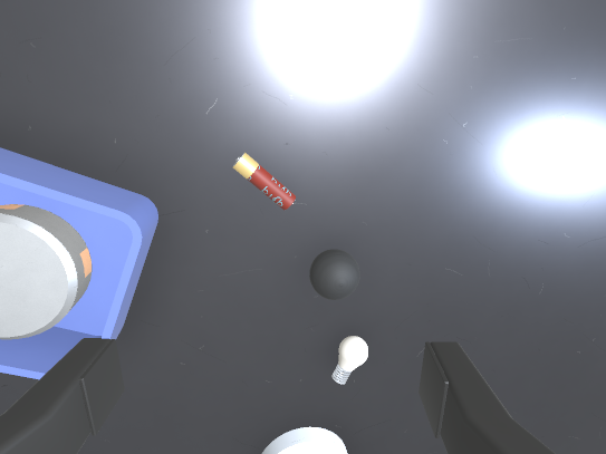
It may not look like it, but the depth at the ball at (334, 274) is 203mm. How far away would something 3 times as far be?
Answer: 609mm
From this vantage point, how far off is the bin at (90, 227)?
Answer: 199mm
